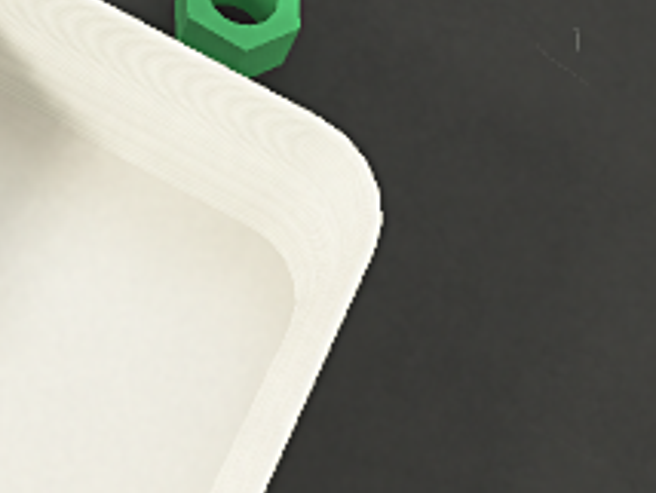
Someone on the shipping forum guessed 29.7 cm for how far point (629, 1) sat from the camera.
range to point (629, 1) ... 40.1 cm
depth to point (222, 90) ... 24.8 cm
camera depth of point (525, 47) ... 37.4 cm
